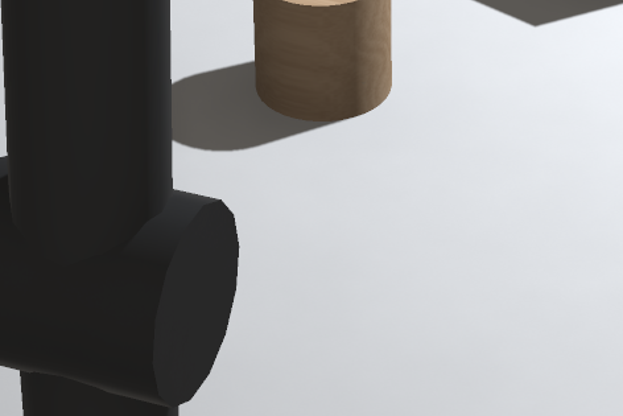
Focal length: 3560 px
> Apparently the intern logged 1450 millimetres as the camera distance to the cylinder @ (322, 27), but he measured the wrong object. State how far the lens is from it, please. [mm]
1192 millimetres
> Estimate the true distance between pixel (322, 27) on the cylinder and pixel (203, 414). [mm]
168 millimetres
